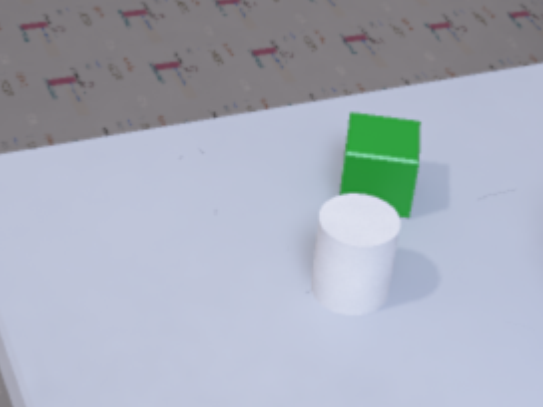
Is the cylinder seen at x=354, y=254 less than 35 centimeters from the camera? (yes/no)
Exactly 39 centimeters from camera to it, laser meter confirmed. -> No.
